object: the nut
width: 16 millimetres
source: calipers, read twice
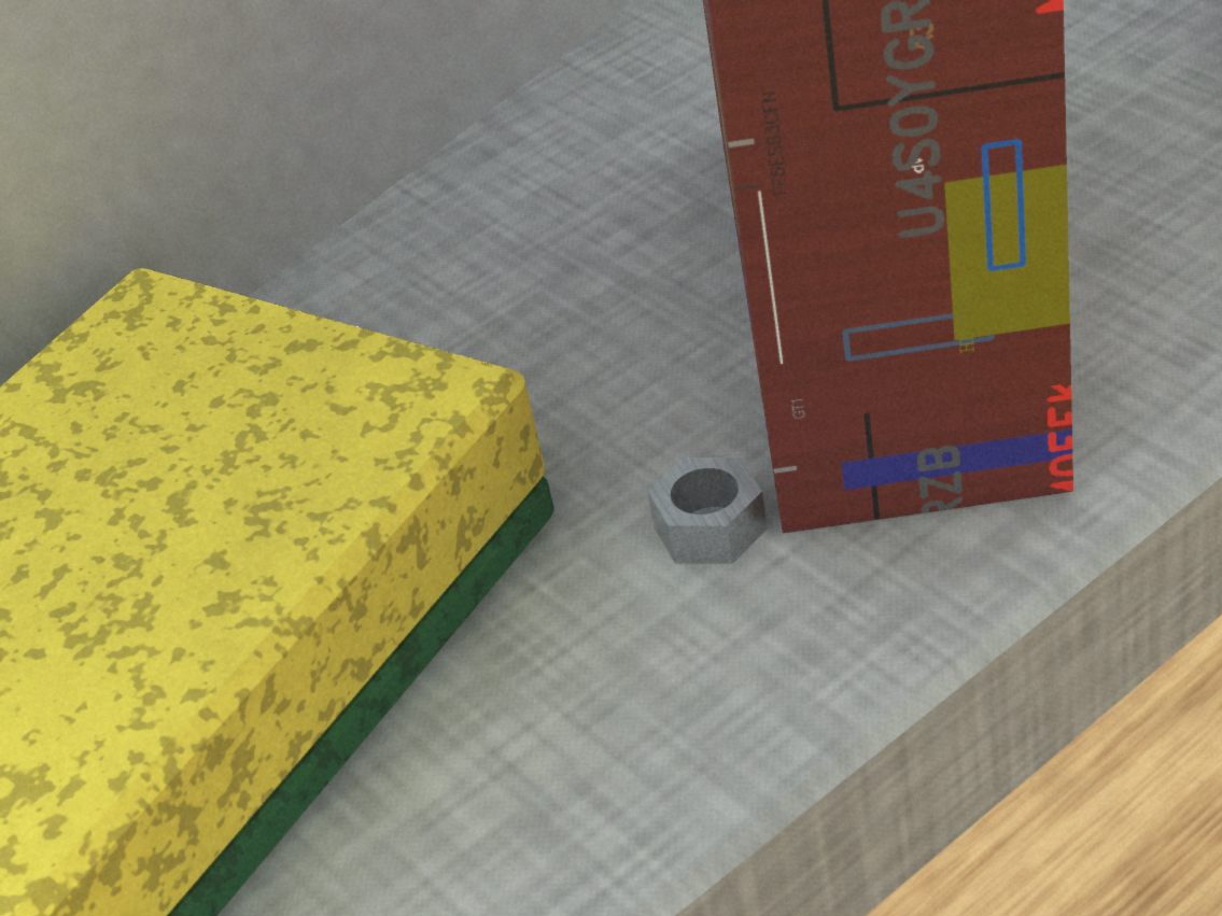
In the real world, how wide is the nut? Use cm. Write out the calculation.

Physical span = 1.6 cm, as given
Answer: 1.6 cm
